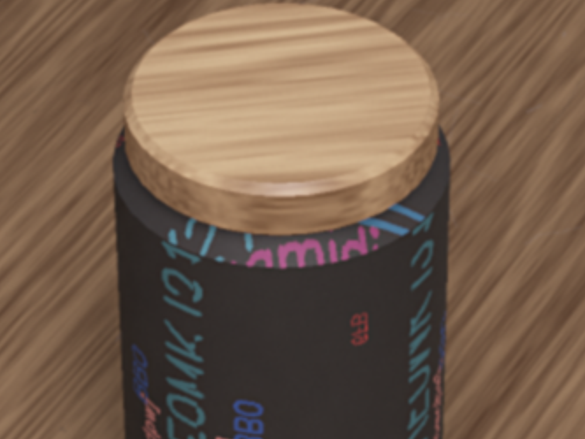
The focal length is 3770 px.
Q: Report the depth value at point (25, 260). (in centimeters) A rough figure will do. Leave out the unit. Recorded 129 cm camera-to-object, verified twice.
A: 129
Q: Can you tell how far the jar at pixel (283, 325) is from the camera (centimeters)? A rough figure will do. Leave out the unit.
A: 105
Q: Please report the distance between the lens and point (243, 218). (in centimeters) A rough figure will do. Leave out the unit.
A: 103
